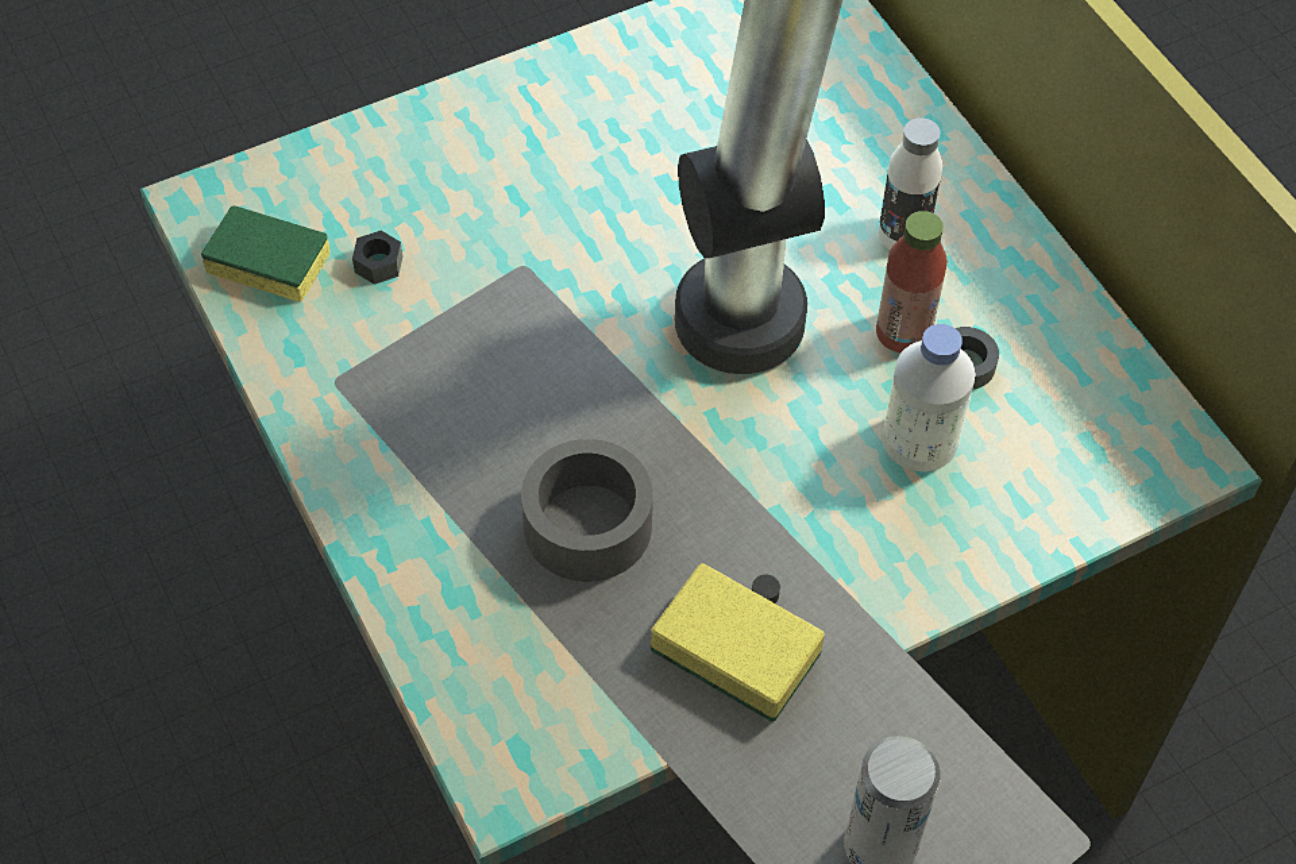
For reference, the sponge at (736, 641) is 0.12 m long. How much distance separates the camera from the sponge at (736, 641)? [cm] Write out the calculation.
Actual span = 12.0 cm (from the question)
Endpoints: (671, 602), (803, 680)
Apparent span = √((803 − 671)² + (680 − 602)²) = 153 px
Focal length ≈ 2030 px
Depth = focal length × actual span / apparent span = 2030 × 12.0 / 153 = 159.2 cm
